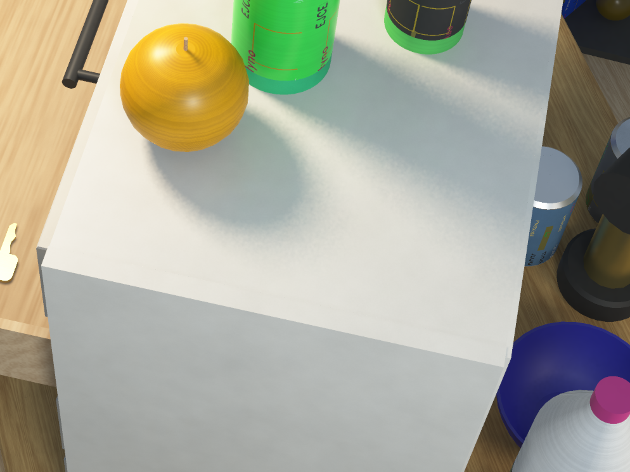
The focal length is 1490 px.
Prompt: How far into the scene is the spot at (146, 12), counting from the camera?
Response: roughly 40.7 inches

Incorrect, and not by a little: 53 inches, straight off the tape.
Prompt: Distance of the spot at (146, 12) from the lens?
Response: 53 inches

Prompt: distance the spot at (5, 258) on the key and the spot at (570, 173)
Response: roughly 28.2 inches

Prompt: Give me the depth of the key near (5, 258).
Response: roughly 59.3 inches

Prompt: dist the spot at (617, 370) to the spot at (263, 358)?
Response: roughly 27.4 inches

